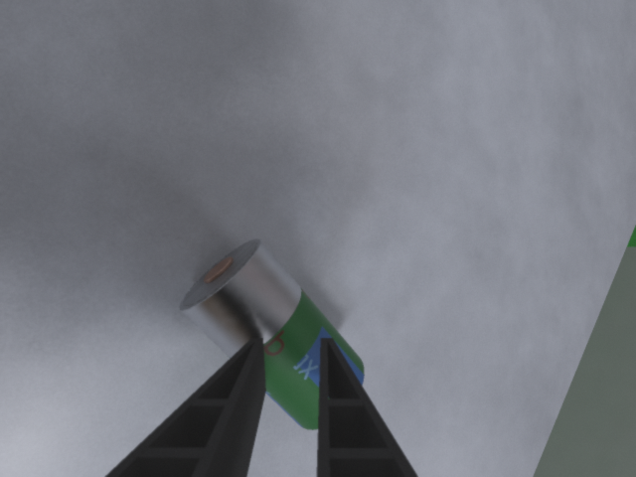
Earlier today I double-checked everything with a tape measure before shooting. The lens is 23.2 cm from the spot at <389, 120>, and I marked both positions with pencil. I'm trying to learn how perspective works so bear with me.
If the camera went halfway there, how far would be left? 11.6 cm
